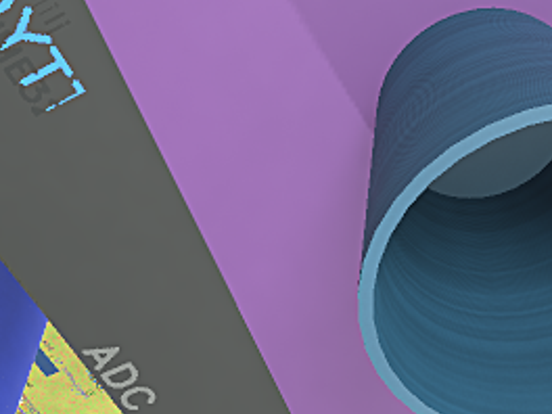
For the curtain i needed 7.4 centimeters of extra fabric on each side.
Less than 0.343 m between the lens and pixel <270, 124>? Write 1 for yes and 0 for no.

1

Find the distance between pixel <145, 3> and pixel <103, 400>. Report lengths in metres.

about 1.243 m

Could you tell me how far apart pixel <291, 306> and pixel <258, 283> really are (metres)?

about 0.014 m

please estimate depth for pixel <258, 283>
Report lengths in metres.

about 0.292 m

